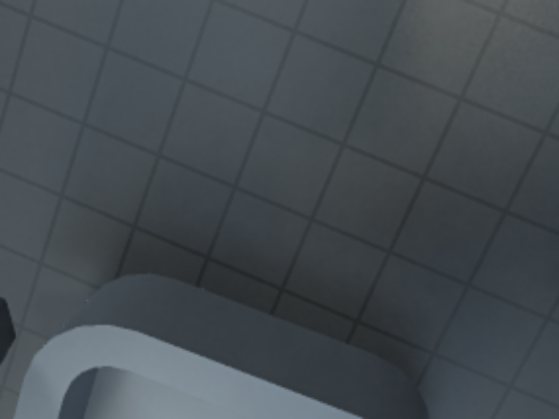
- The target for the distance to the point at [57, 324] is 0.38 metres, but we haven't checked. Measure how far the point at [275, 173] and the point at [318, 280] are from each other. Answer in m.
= 0.022
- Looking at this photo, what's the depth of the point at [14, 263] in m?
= 0.136
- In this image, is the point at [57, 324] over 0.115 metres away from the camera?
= Yes
